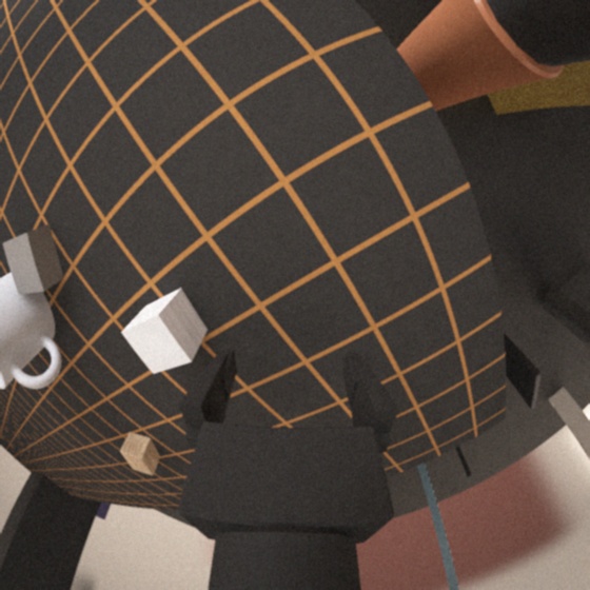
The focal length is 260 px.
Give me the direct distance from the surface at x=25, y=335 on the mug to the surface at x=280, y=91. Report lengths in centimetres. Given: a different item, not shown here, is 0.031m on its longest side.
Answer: 25.9 centimetres
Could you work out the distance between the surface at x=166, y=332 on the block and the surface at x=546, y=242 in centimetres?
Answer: 178.8 centimetres
